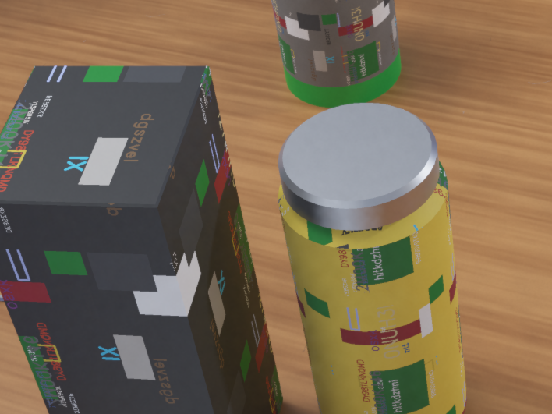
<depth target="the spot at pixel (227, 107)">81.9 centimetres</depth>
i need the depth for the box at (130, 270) That's 49.5 centimetres.
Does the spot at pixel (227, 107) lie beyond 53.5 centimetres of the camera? Yes
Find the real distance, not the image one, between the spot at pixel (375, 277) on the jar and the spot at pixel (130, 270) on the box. 9.8 centimetres
